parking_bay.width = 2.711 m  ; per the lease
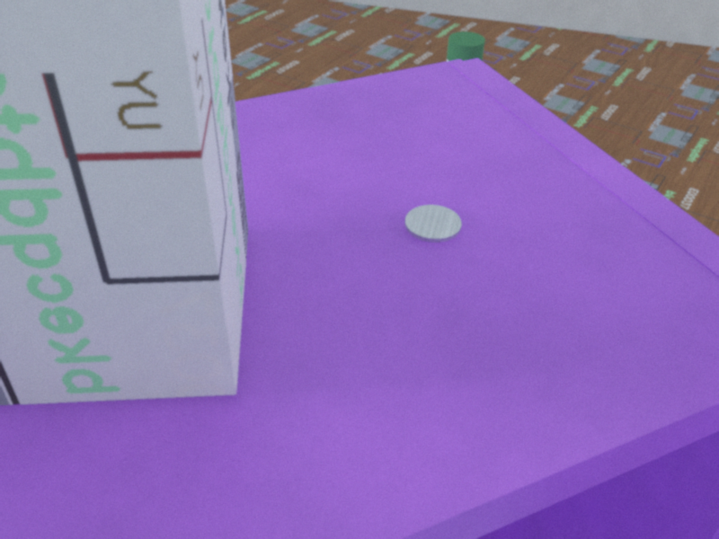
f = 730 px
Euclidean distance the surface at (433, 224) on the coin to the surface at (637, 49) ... 2.738 m.
